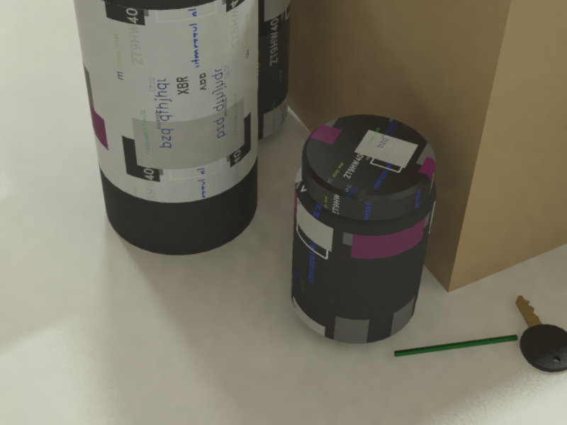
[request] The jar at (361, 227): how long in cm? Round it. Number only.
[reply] 11
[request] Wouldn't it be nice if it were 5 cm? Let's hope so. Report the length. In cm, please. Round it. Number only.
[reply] 11
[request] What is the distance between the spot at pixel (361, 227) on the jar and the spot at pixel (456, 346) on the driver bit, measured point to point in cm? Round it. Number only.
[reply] 10
